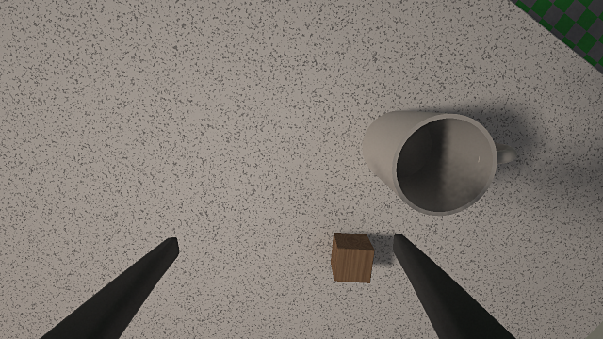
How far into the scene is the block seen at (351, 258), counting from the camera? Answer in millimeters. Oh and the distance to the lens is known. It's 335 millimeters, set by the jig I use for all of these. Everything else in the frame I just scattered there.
335 millimeters
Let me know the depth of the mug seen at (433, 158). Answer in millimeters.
about 335 millimeters
